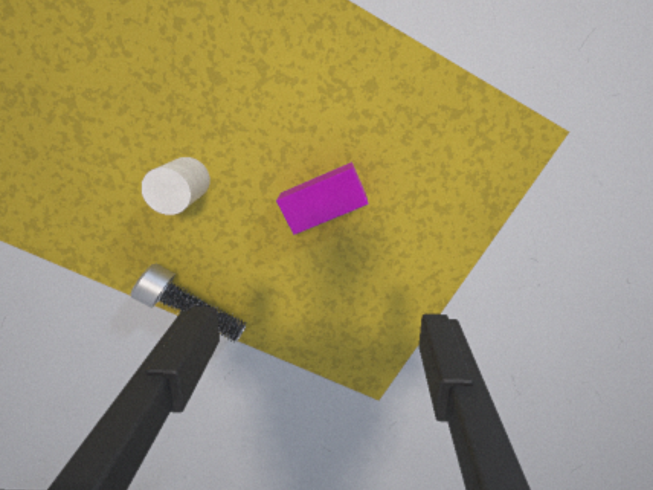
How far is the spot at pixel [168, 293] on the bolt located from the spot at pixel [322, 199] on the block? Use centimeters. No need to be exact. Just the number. 12
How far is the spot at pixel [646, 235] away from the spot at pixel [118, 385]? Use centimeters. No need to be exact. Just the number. 38
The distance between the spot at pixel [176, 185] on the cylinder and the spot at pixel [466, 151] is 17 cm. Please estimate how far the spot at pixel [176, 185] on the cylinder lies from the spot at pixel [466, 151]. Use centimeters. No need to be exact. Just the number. 17
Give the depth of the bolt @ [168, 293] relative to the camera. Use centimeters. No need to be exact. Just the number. 26
